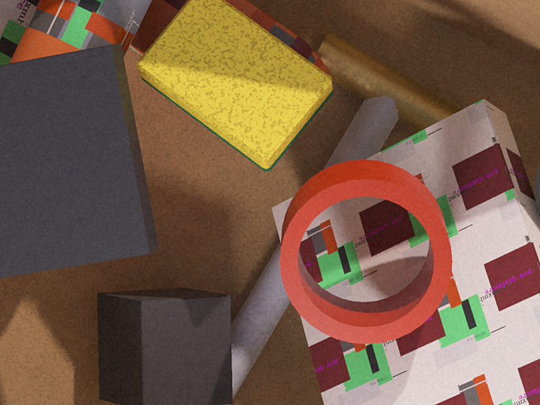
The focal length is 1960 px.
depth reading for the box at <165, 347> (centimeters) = 119
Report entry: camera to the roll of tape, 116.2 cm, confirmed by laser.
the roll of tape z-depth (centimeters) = 116.2
